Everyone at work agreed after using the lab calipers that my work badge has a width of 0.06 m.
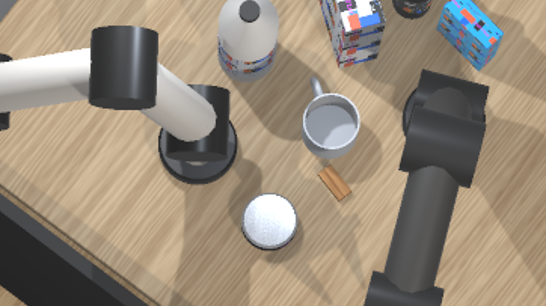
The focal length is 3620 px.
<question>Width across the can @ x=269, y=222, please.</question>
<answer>0.08 m</answer>
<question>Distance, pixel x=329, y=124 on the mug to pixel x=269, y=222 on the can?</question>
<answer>0.18 m</answer>
